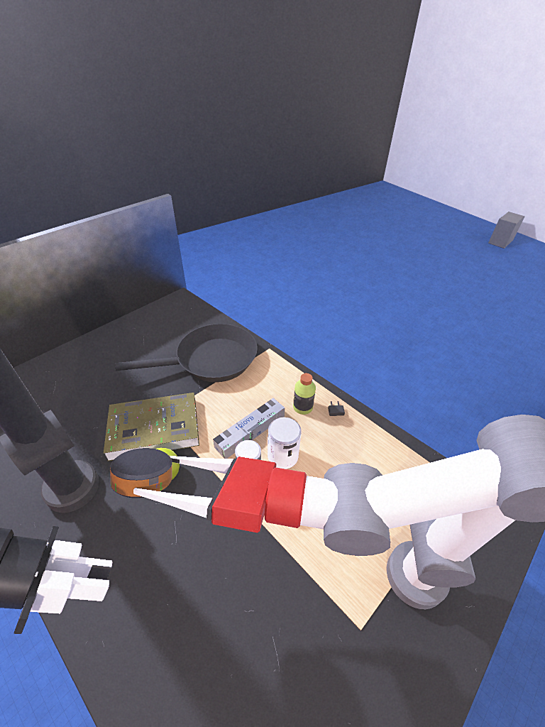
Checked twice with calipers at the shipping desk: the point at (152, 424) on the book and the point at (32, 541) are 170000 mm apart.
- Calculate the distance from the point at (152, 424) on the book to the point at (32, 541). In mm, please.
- 170000 mm can't be right. It looks like about 569 mm.
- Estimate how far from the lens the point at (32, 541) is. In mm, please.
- about 350 mm
